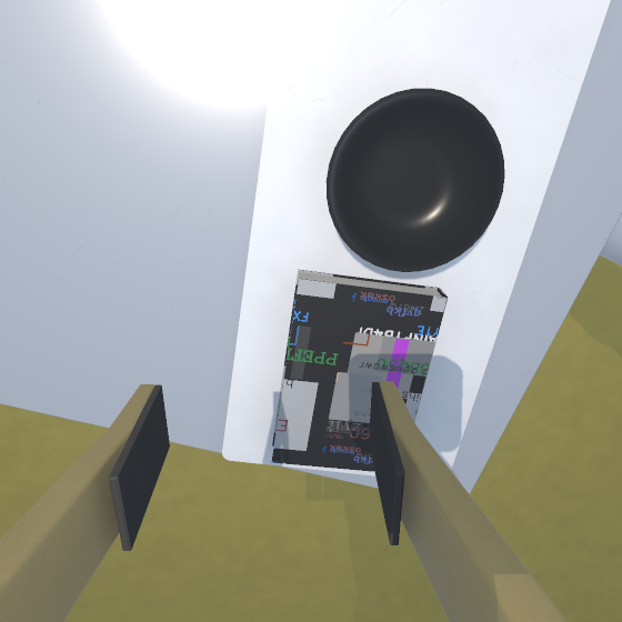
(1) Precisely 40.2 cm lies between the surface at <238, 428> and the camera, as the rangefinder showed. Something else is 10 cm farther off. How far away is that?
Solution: 50.2 cm
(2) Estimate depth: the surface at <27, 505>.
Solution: 131.6 cm
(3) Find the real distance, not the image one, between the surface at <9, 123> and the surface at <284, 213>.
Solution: 17.8 cm
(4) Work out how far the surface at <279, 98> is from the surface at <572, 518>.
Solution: 153.3 cm
